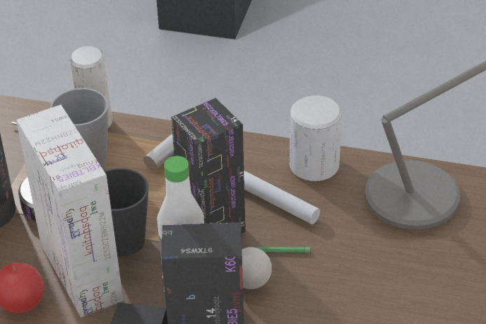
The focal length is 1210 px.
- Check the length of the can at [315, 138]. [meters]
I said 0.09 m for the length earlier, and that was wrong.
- ~0.13 m
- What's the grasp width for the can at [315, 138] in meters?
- ~0.07 m
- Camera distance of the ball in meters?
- ~1.61 m
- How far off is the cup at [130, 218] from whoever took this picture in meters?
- ~1.64 m
